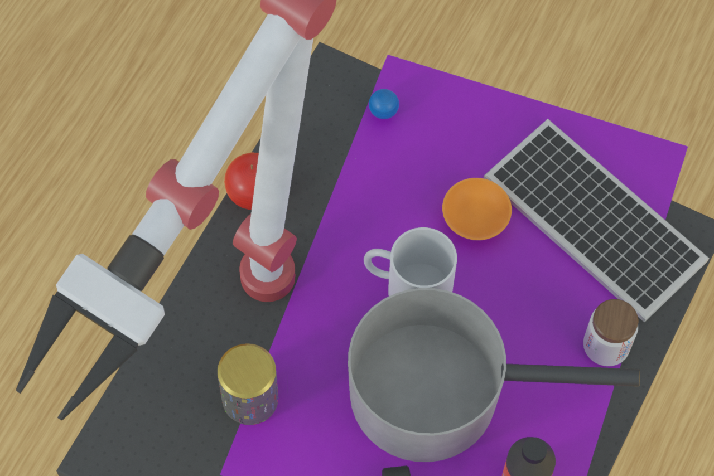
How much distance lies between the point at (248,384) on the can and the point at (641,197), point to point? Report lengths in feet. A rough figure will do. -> around 2 feet
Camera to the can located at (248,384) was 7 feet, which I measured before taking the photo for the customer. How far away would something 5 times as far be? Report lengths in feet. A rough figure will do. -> 35 feet
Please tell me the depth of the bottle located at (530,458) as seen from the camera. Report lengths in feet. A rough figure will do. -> around 7 feet
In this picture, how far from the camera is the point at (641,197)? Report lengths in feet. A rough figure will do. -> around 8 feet
